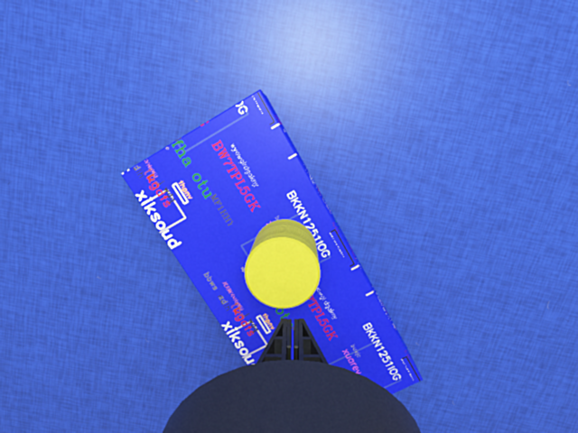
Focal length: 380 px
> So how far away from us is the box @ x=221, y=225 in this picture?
~9.7in
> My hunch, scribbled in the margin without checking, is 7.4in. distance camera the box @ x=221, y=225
~9.7in
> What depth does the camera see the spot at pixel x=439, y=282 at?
~11.8in
